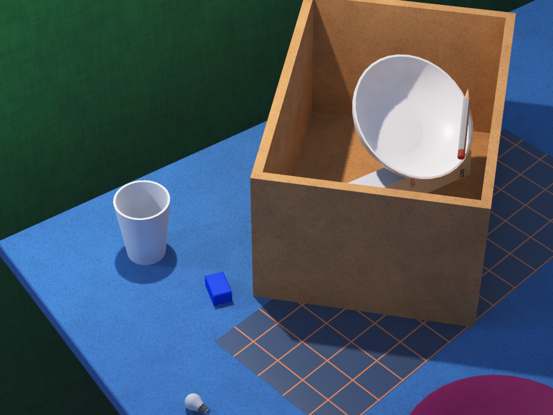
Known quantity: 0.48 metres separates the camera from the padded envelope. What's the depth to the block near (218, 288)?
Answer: ~2 metres
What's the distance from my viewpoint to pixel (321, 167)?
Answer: ~2.19 metres
